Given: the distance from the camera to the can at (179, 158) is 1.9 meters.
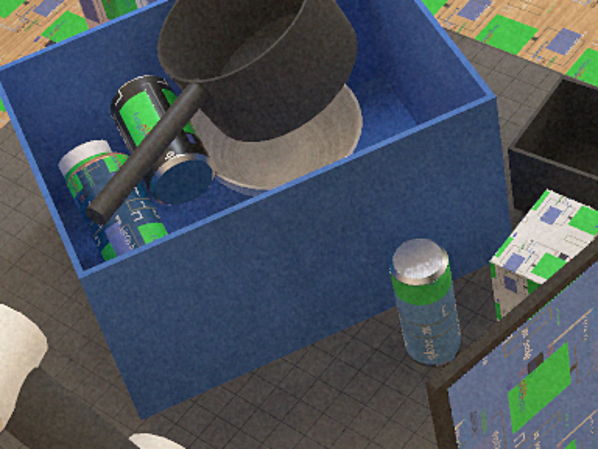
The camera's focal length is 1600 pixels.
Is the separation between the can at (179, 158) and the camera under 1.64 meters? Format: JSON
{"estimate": false}
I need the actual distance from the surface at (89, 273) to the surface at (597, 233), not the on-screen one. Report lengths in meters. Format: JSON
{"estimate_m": 0.56}
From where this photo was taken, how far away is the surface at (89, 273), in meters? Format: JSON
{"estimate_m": 1.75}
